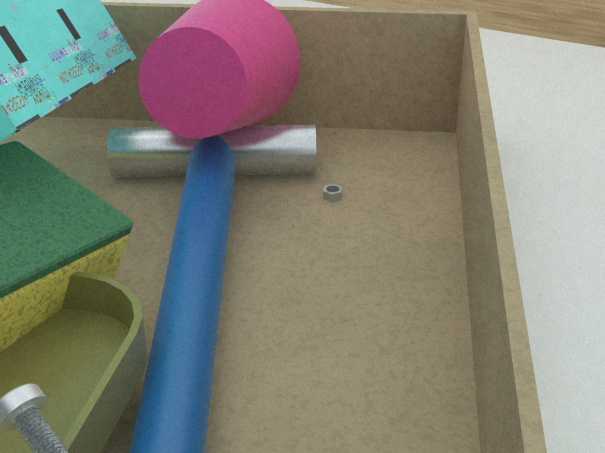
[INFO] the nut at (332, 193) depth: 45.6 cm.
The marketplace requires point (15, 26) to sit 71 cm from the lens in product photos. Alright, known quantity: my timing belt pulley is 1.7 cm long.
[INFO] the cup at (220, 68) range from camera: 41.2 cm.
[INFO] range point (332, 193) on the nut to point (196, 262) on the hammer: 11 cm.
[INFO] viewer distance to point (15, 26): 36.7 cm.
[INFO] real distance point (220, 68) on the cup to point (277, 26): 7 cm.
